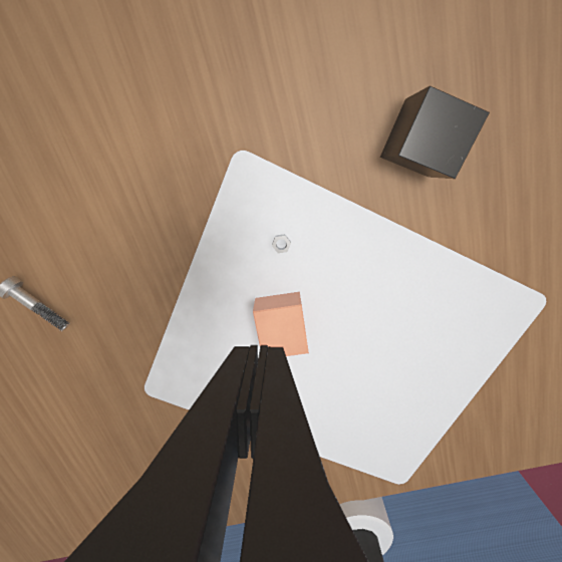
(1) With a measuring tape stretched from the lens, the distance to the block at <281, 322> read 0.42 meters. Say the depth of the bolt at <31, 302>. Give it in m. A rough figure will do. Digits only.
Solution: 0.44
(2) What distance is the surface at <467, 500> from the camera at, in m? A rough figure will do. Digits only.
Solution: 0.83
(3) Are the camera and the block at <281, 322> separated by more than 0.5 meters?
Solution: no
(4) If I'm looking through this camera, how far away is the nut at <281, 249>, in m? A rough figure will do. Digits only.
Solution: 0.43
